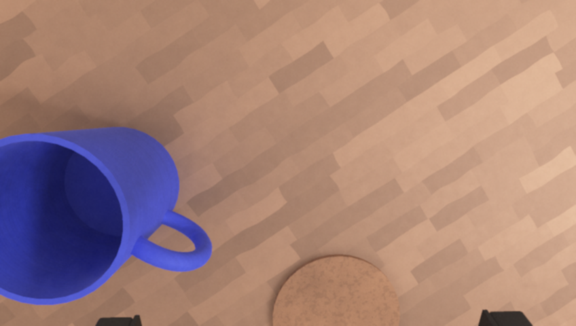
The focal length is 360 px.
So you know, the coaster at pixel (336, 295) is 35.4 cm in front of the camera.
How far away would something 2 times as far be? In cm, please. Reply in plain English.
That would be 70.8 cm.
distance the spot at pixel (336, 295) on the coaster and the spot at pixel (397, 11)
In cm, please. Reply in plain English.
The segment joining the spot at pixel (336, 295) on the coaster and the spot at pixel (397, 11) has a length of 27.4 cm.
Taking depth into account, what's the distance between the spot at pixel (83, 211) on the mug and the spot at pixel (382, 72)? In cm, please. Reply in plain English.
The straight-line distance between the spot at pixel (83, 211) on the mug and the spot at pixel (382, 72) is 30.4 cm.
